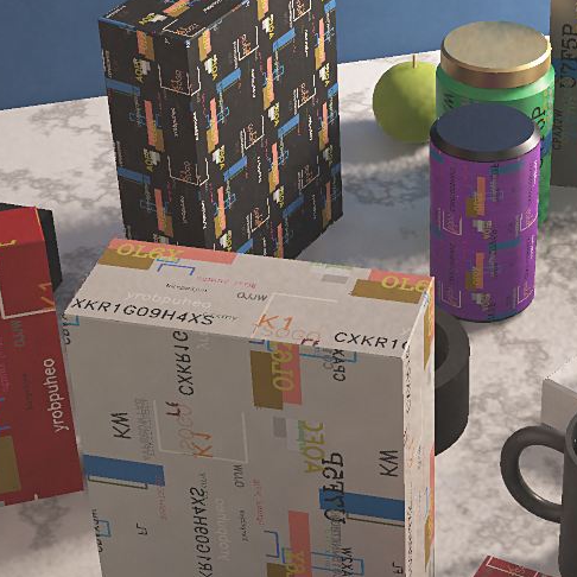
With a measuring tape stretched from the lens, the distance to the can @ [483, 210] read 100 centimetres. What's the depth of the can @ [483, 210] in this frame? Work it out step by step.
Distance from the camera ≈ 100.0 cm (from the question)
No estimate is needed, so the answer is 100.0 cm.
